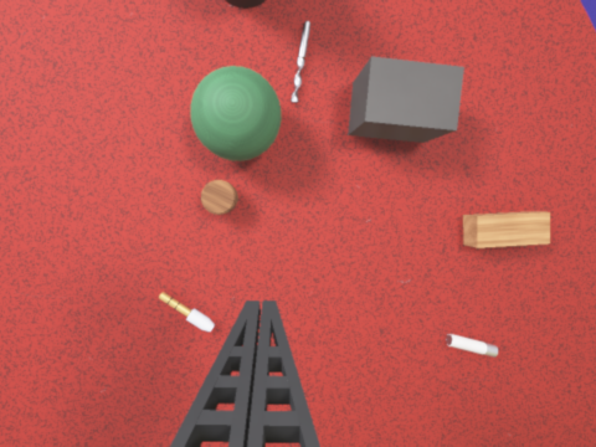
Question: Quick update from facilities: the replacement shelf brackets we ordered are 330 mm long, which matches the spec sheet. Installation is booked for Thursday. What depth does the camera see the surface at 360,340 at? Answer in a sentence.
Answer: Along the camera's viewing axis, the surface at 360,340 is 299 mm out.

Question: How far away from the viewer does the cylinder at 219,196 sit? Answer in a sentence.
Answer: The depth at the cylinder at 219,196 is 256 mm.

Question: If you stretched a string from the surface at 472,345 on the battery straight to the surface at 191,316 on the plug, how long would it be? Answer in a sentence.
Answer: From the surface at 472,345 on the battery to the surface at 191,316 on the plug it is 248 mm.

